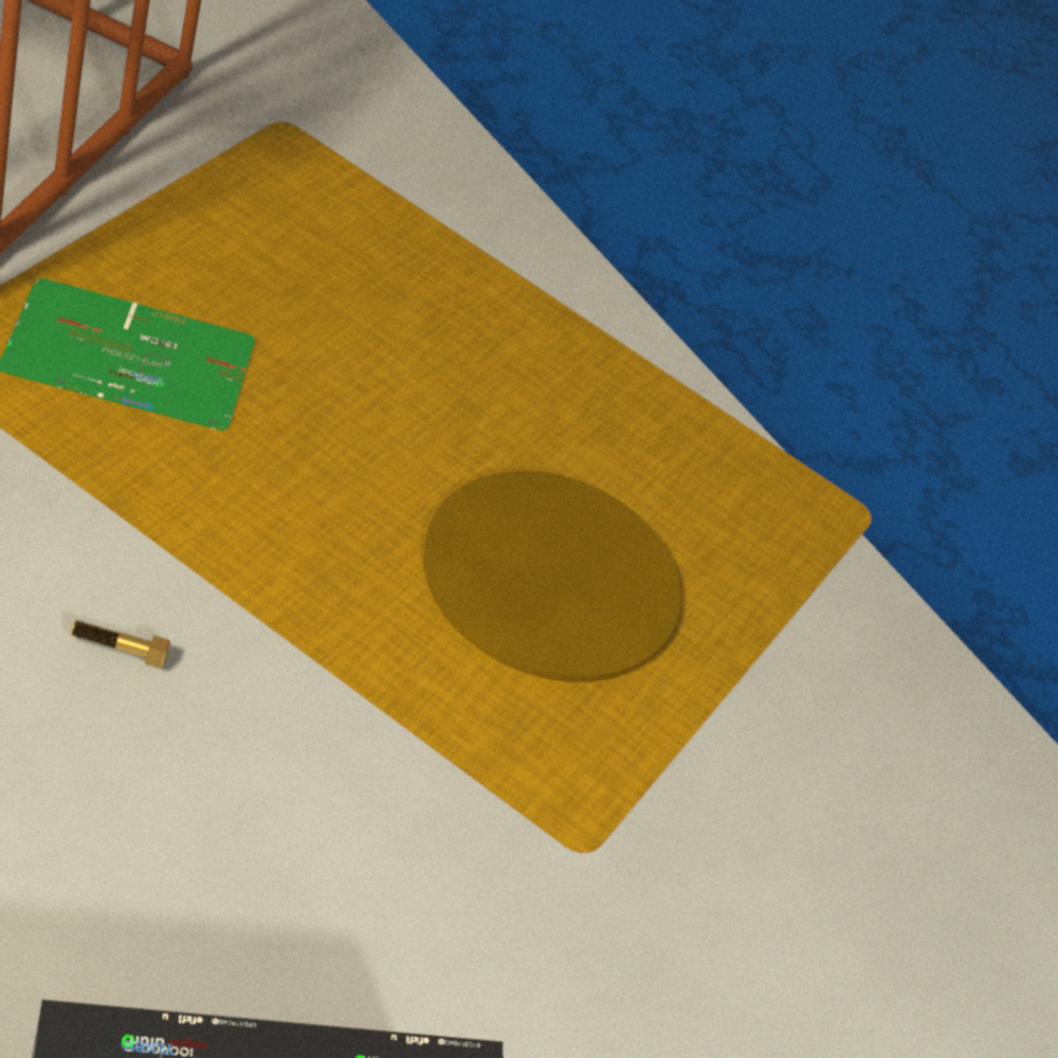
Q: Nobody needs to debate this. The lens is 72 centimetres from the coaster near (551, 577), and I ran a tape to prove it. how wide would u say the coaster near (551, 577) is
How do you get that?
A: Depth: about 72.0 cm (from the question)
Endpoints: (429, 524), (673, 628)
Apparent size = sqrt((673 - 429)^2 + (628 - 524)^2) = 265 px
Focal length: about 1980 px
Physical size = depth * apparent size / focal length = 72.0 * 265 / 1980 = 9.6 cm
